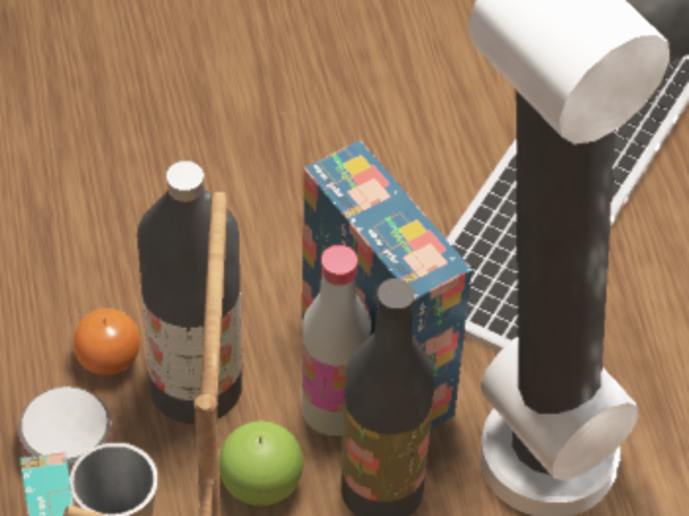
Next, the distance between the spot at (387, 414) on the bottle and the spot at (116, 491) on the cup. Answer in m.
Roughly 0.28 metres.
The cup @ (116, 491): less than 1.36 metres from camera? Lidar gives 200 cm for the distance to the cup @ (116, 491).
Nope.
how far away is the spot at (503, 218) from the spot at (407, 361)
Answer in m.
Roughly 0.4 metres.
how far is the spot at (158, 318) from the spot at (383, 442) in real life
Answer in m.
Roughly 0.23 metres.
